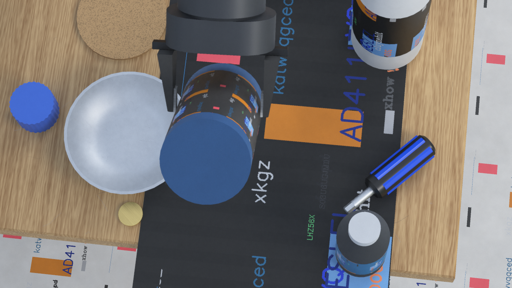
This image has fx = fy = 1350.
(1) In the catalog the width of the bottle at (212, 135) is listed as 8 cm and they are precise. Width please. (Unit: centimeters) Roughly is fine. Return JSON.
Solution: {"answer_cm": 8}
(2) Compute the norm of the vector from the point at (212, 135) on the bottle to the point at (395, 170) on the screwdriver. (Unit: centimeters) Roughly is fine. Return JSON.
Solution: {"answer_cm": 53}
